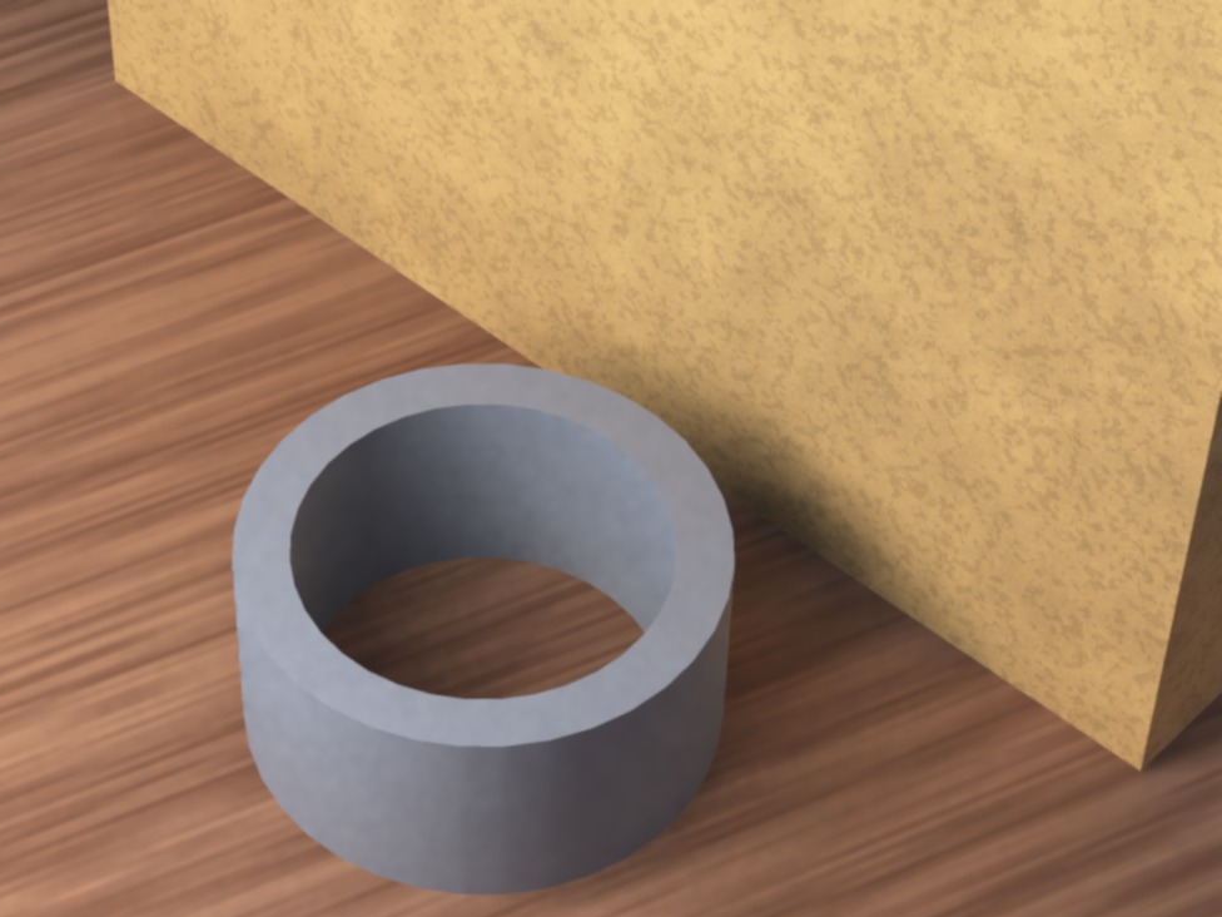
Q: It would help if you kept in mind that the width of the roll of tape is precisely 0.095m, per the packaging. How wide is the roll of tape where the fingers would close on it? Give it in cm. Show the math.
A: Physical size ≈ 9.5 cm (from the question)
So the width is 9.5 cm.
